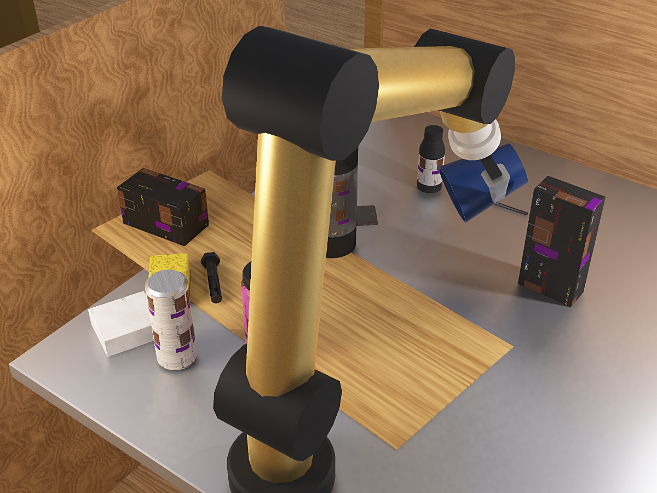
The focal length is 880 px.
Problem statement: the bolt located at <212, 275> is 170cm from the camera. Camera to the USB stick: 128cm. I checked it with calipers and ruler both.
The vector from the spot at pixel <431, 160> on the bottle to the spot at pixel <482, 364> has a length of 55cm.
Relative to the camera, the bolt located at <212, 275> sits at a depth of 170cm.
